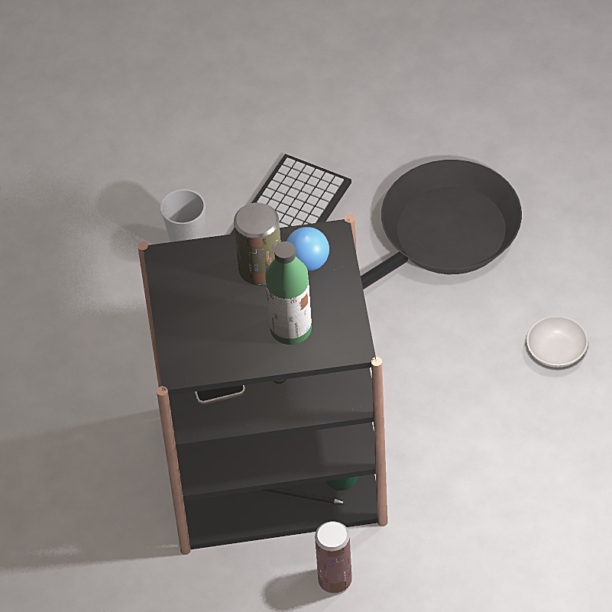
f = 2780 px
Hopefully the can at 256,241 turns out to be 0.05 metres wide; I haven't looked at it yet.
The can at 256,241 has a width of 0.06 metres.
